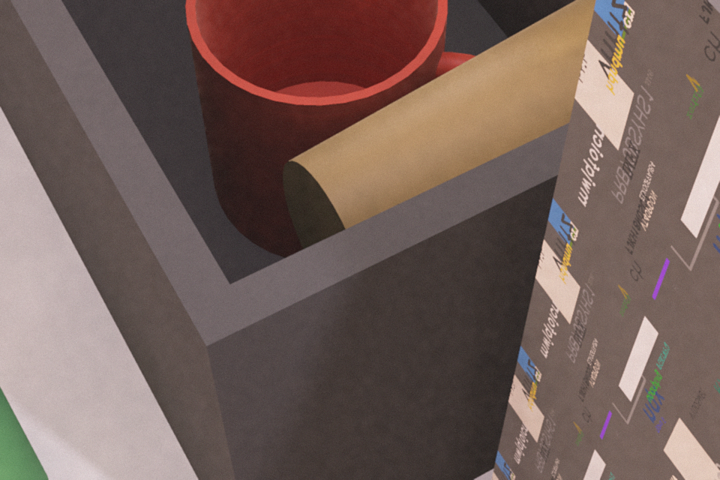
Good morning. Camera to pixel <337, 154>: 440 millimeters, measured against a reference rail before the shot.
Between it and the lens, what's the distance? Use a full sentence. The depth of pixel <337, 154> is 440 millimeters.
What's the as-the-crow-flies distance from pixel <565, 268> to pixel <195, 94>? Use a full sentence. From pixel <565, 268> to pixel <195, 94> it is 348 millimeters.
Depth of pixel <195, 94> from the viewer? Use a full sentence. The distance between the lens and pixel <195, 94> is 633 millimeters.
